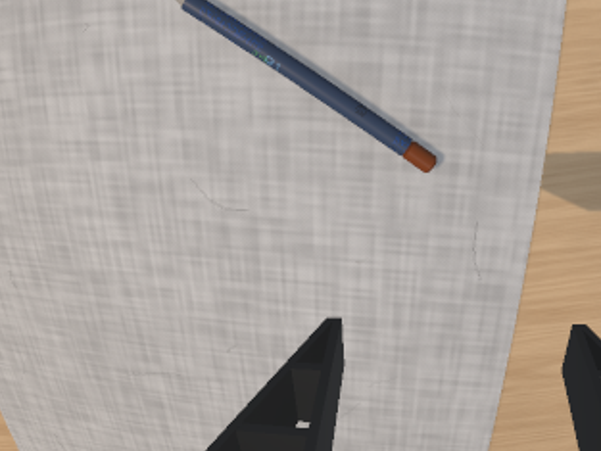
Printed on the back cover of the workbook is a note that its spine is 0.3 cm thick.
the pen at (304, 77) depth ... 20.3 cm.
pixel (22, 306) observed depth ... 29.3 cm.
